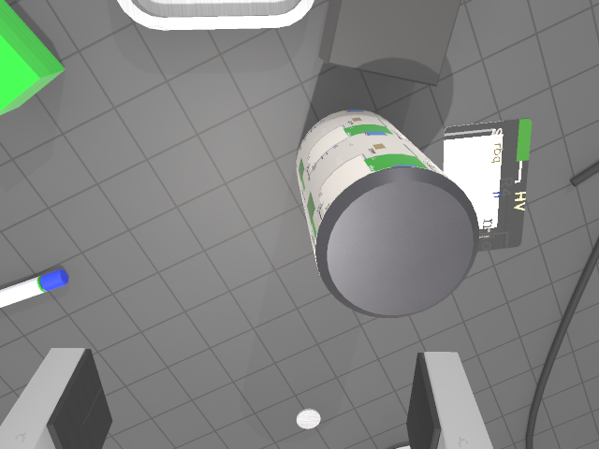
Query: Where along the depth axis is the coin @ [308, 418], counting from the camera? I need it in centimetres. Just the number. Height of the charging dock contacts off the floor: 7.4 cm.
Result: 38.7
